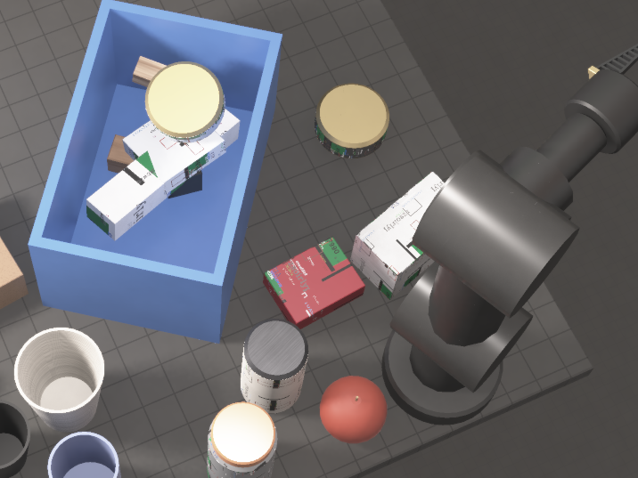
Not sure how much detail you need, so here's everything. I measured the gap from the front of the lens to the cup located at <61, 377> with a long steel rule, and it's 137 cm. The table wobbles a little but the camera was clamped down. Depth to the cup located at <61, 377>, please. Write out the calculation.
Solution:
Distance ≈ 137.0 cm (given)
Answer: 137.0 cm
